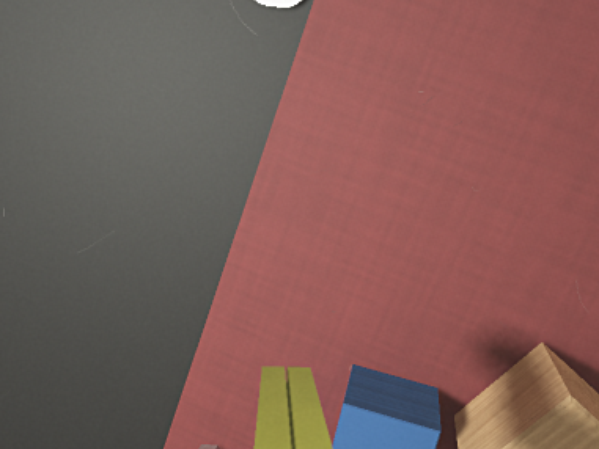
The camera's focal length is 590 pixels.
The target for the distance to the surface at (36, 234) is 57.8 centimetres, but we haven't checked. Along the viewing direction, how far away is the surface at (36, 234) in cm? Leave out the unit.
30.7
